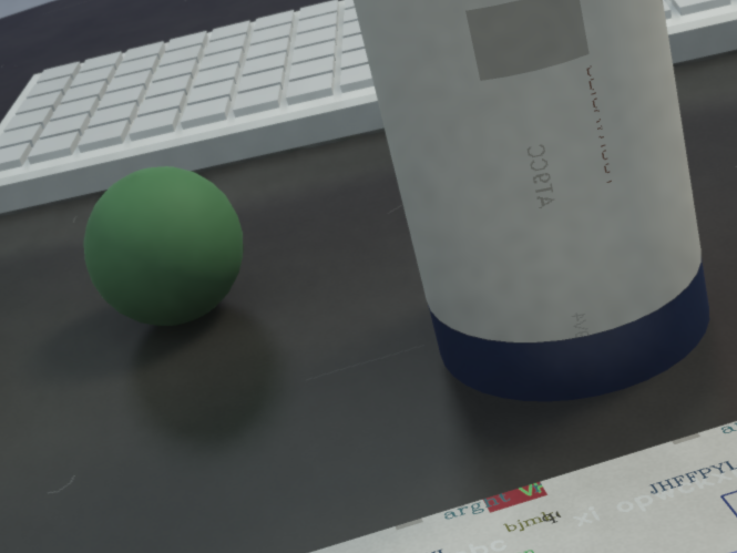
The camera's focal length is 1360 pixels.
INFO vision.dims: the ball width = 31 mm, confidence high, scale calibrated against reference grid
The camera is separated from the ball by 260 mm.
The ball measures 31 mm across.
